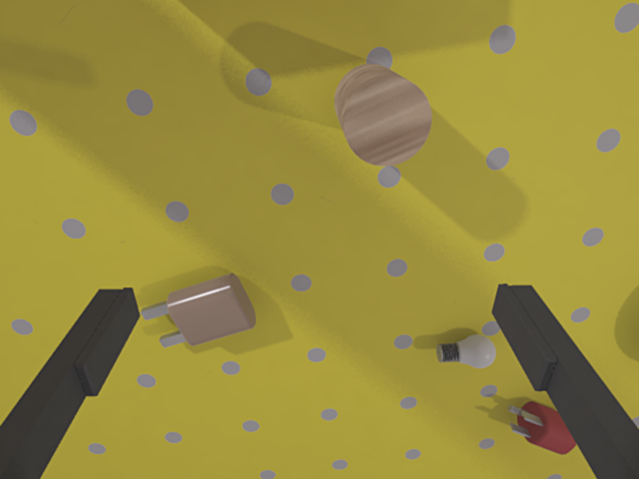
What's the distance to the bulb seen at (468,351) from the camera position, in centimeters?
Approximately 26.5 centimetres.
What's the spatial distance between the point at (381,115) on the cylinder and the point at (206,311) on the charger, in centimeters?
Approximately 14.4 centimetres.
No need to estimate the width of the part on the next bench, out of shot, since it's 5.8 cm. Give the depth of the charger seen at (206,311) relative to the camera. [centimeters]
Approximately 23.8 centimetres.
